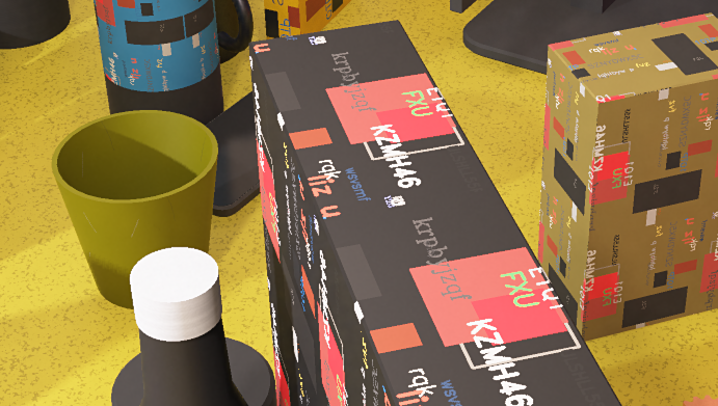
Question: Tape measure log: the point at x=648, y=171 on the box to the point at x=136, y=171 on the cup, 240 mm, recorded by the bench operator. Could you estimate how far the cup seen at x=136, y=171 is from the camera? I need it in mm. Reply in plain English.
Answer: 722 mm.

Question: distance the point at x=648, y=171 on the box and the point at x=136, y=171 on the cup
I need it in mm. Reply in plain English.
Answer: 240 mm, going by the figure you gave.

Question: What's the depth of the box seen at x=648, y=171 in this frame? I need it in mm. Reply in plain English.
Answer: The camera is 630 mm from the box seen at x=648, y=171.

